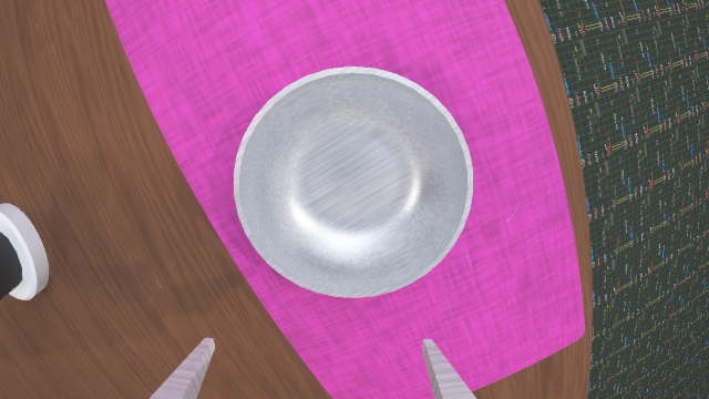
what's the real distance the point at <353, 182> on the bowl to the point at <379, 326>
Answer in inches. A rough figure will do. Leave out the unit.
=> 4
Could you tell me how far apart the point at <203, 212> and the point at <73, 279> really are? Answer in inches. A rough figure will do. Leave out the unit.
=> 6
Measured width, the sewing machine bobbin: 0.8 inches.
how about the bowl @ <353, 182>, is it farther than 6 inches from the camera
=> yes
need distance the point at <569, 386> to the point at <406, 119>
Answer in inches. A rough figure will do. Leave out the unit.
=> 12
